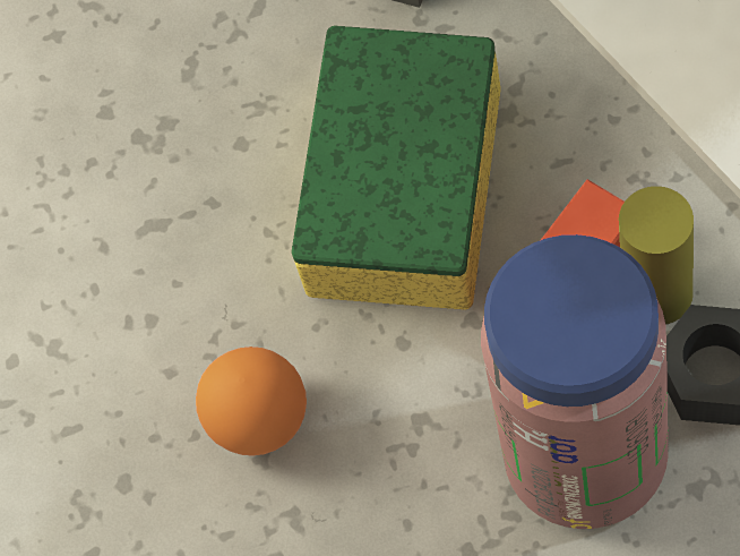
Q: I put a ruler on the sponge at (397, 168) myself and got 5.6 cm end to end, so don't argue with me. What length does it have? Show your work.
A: Actual span = 5.6 cm, as given
There's nothing to calculate: the length is 5.6 cm.
